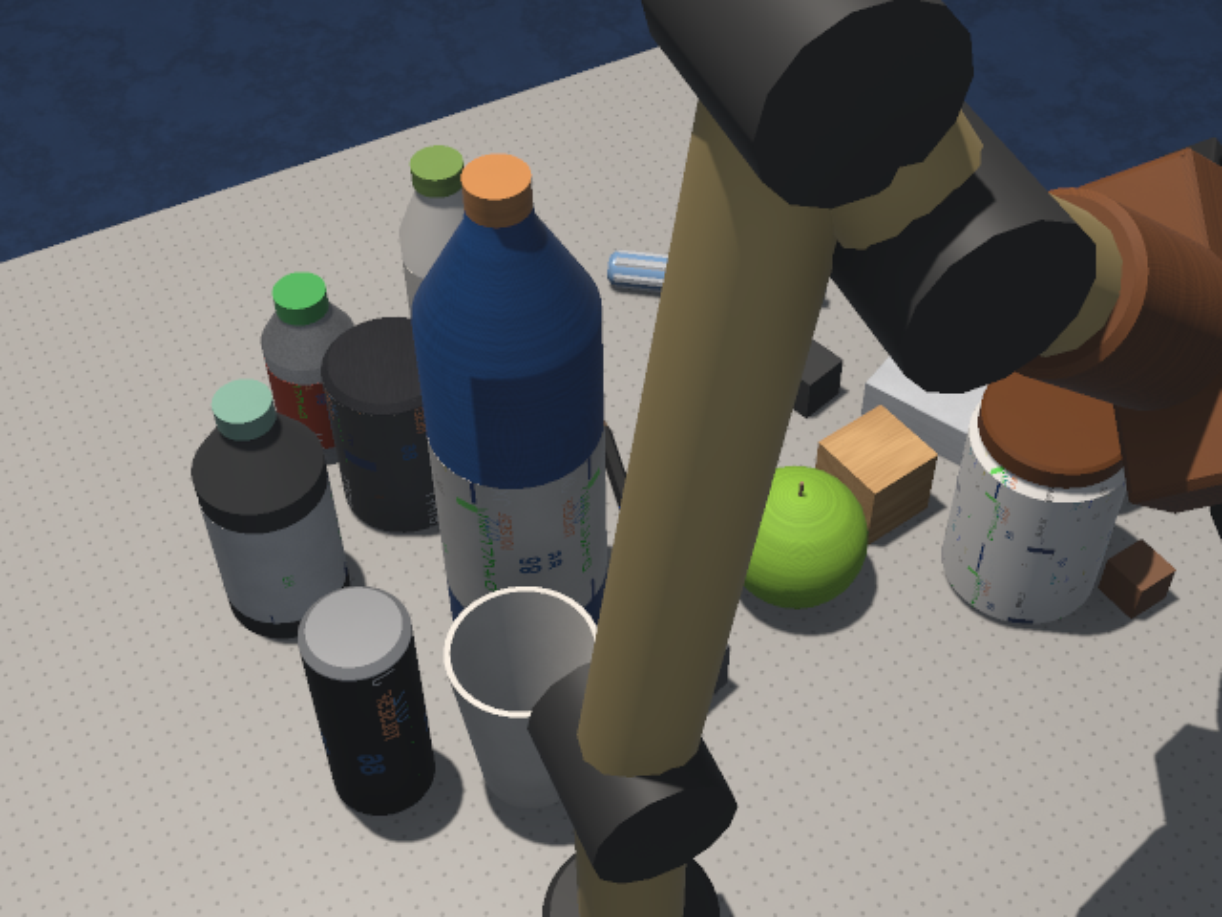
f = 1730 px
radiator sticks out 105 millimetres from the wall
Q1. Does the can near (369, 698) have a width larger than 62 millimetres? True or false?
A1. False

